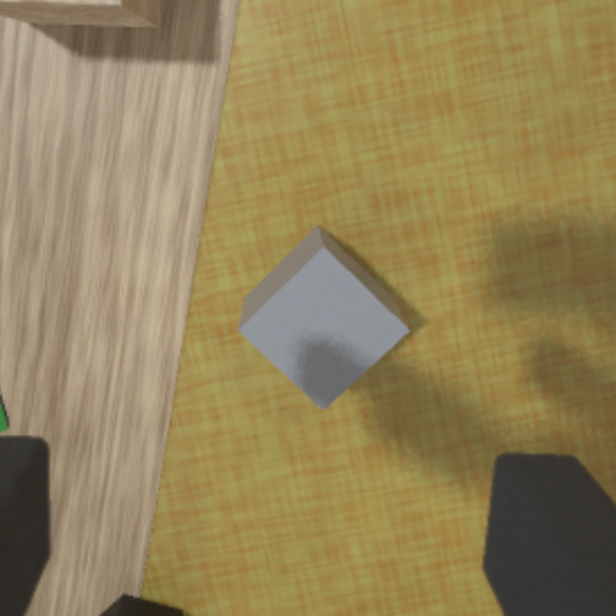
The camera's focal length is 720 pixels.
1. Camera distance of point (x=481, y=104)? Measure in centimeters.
22.8 cm or so.
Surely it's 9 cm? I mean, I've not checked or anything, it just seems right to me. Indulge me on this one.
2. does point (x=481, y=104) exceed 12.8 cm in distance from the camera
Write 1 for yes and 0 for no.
1
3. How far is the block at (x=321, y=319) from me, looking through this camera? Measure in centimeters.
I'd say 21 cm.
